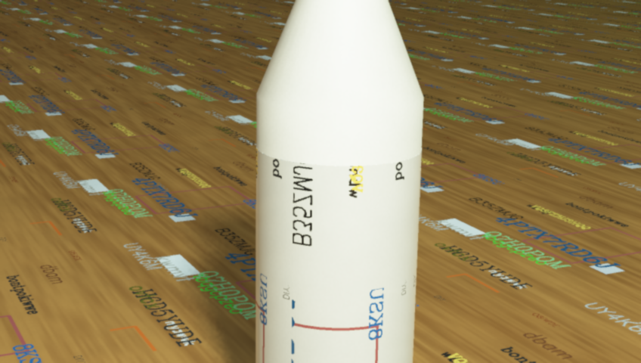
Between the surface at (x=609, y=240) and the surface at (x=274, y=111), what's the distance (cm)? 31.3
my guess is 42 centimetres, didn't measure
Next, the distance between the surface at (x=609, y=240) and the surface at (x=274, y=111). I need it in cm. 31.3
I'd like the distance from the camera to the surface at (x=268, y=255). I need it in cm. 33.2
